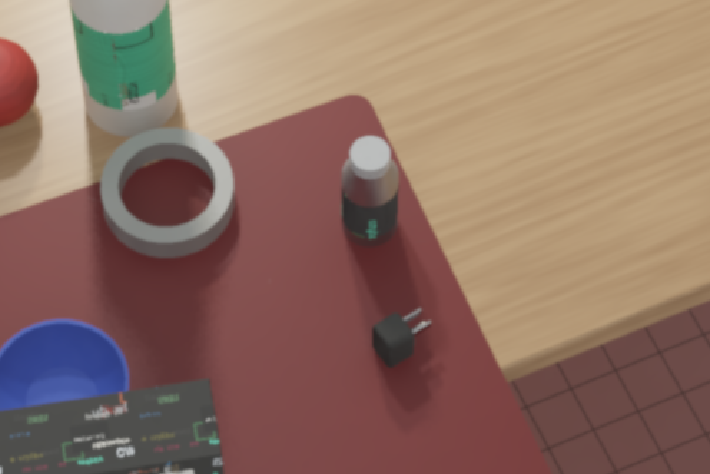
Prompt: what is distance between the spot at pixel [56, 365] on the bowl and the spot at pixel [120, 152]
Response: 0.2 metres

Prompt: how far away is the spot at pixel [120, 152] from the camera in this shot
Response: 2.2 metres

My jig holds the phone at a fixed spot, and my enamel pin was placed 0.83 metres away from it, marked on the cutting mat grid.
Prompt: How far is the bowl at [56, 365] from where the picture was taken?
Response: 2.2 metres

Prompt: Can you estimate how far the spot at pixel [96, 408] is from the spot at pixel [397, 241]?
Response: 0.4 metres

